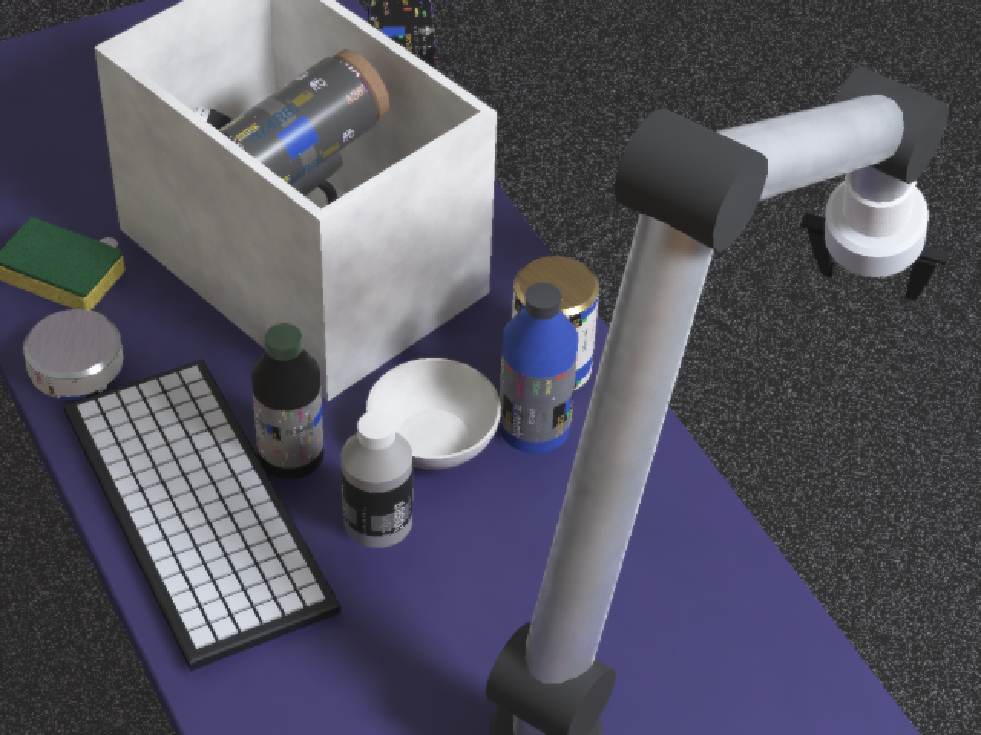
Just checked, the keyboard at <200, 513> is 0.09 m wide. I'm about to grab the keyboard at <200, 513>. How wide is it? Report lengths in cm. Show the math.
Actual span ~ 9.0 cm (as stated)
So the width is 9.0 cm.
